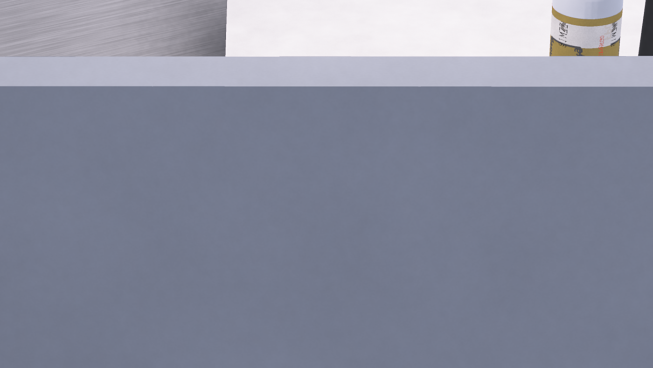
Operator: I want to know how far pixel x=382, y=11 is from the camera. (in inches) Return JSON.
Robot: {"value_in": 45.6}
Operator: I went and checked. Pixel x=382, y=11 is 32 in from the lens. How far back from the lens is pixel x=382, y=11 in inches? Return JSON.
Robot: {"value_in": 32}
